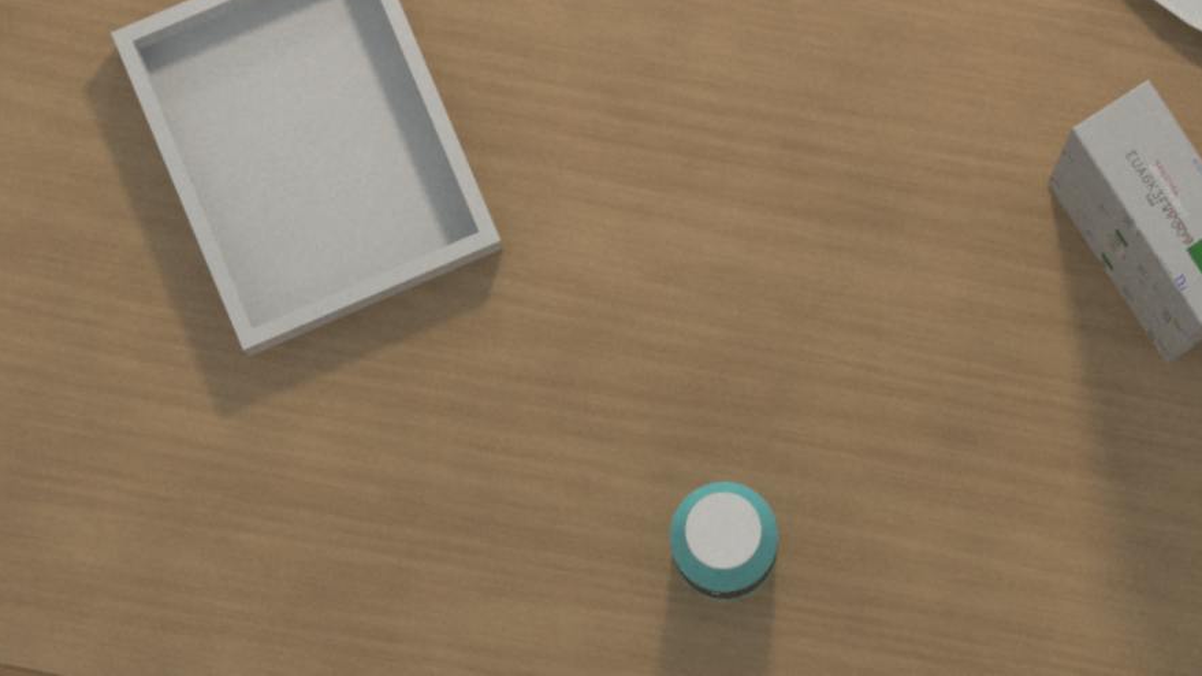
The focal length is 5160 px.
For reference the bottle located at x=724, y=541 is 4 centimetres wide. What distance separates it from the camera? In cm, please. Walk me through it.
Actual span = 4.0 cm (from the question)
Edges: (670, 541), (777, 541)
Span in pixels = 777 - 670 = 107 px
Depth = focal length * actual span / span in pixels = 5160 * 4.0 / 107 = 192.9 cm
